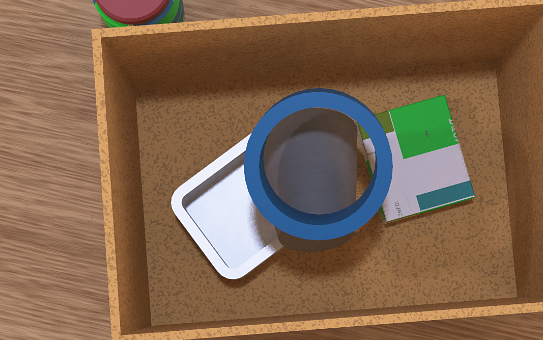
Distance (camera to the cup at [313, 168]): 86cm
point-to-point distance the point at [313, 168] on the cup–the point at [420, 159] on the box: 13cm
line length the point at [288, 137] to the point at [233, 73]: 11cm
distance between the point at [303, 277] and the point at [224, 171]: 10cm
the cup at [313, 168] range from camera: 86cm
